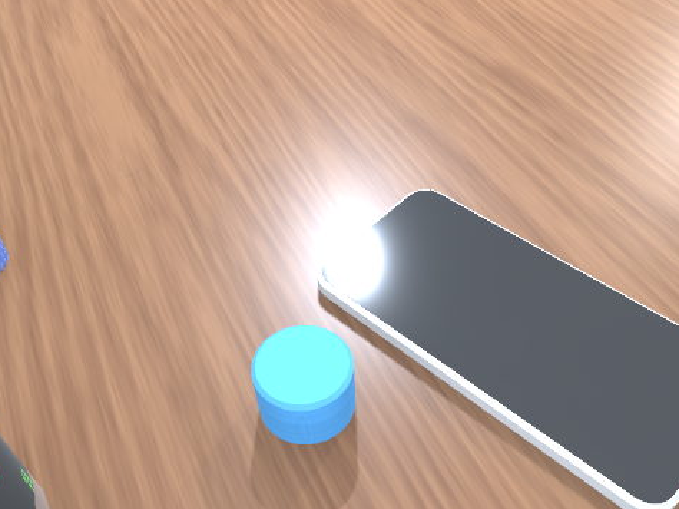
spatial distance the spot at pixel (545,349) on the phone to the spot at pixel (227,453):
5 inches
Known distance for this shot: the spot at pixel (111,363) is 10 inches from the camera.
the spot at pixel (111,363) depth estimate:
10 inches
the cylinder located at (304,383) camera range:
9 inches
